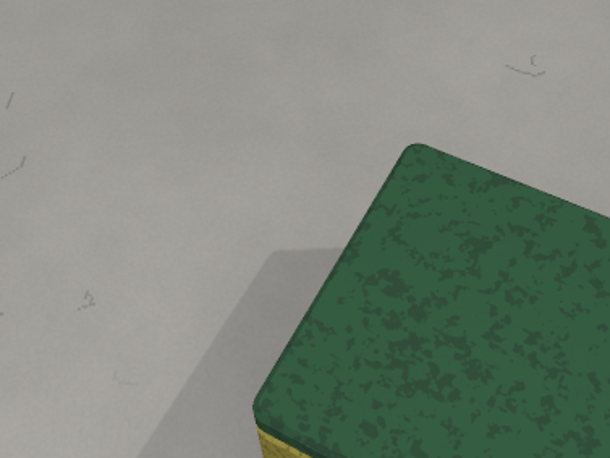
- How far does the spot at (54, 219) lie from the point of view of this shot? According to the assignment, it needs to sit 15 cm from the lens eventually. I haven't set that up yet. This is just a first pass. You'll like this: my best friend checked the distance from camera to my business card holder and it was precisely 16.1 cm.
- 19.2 cm
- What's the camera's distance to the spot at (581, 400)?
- 12.8 cm
